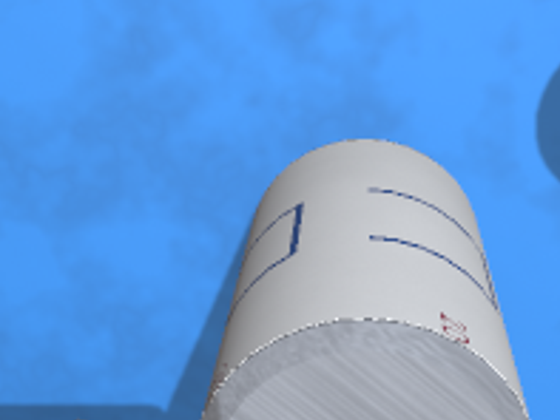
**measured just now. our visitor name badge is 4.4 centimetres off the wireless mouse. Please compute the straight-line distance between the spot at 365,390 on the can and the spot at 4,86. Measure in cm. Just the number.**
16

